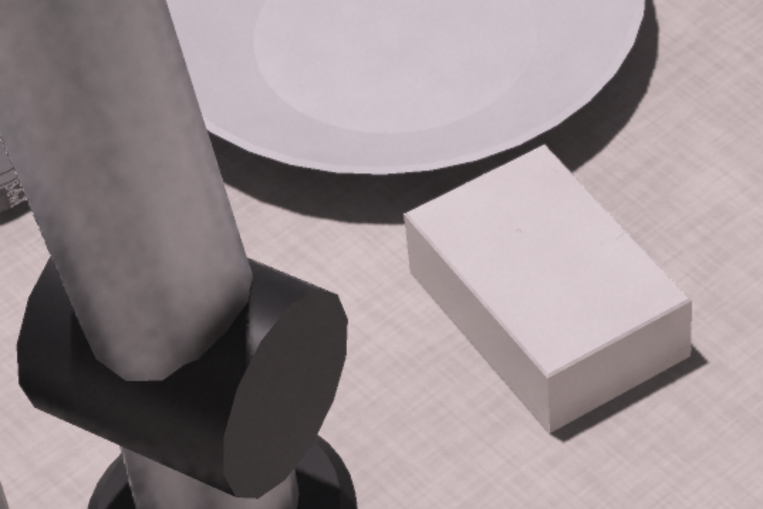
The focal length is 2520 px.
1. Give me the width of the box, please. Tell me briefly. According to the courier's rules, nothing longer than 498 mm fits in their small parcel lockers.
roughly 56 mm
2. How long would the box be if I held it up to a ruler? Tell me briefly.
It measures roughly 82 mm.
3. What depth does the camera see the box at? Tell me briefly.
It's 743 mm away.
